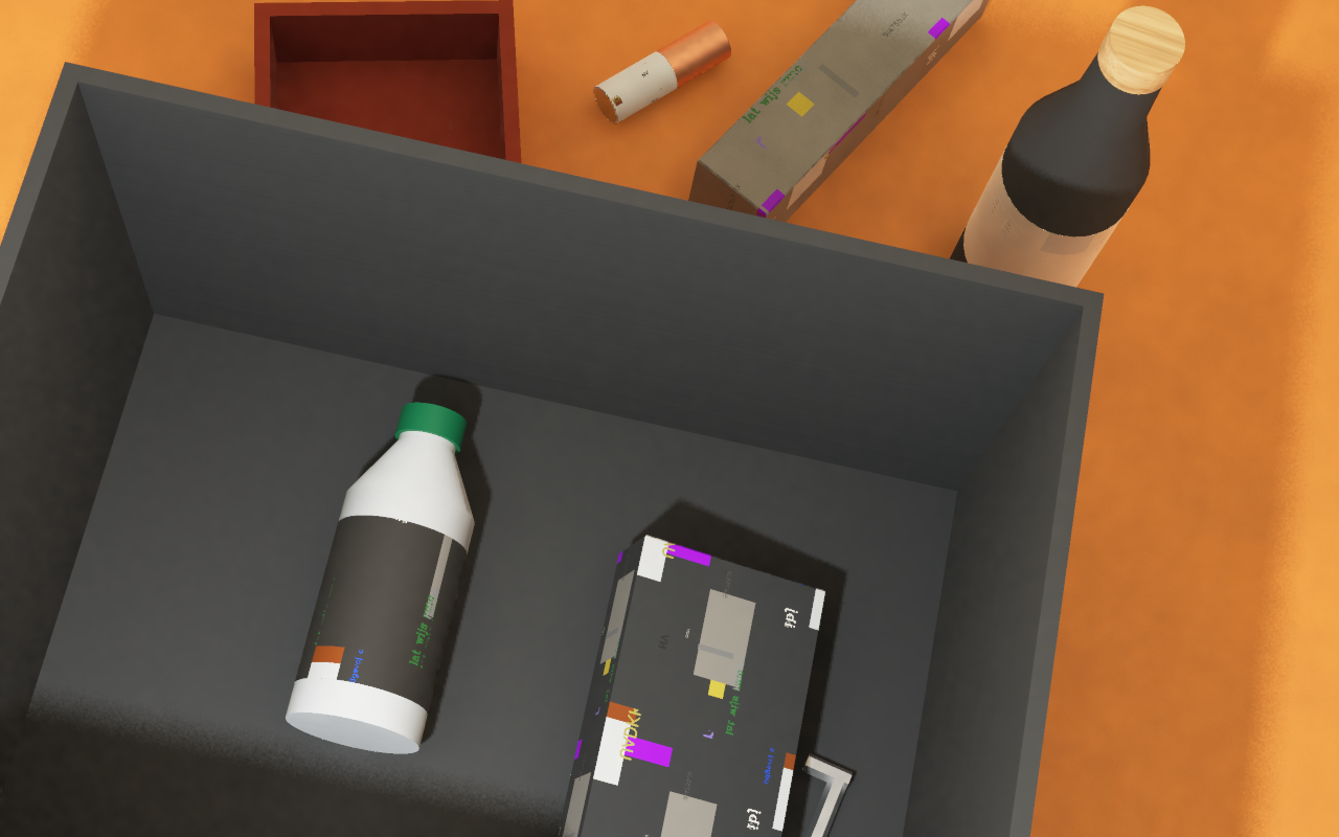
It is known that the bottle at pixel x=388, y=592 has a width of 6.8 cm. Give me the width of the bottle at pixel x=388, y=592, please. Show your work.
True span ≈ 6.8 cm (your figure)
No estimate is needed, so the answer is 6.8 cm.
